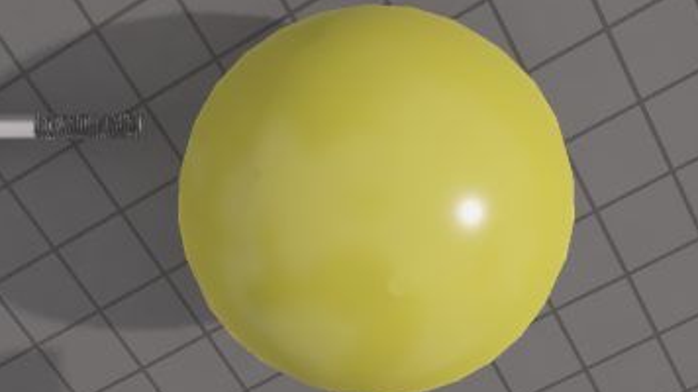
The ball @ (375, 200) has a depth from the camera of 0.117m.
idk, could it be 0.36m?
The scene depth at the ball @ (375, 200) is 0.117m.
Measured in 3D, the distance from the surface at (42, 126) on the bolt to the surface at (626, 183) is 0.115m.
